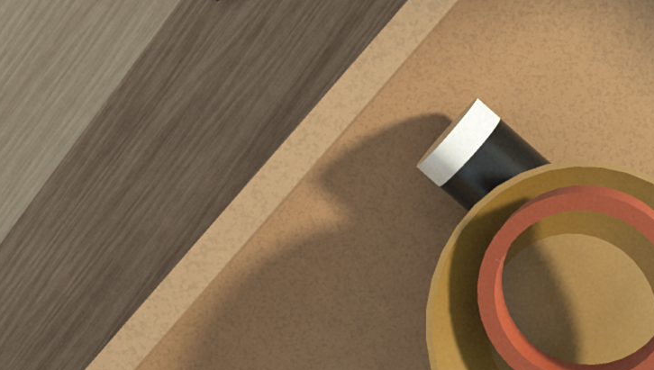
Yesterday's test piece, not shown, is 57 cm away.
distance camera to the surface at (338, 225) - 56.3 cm
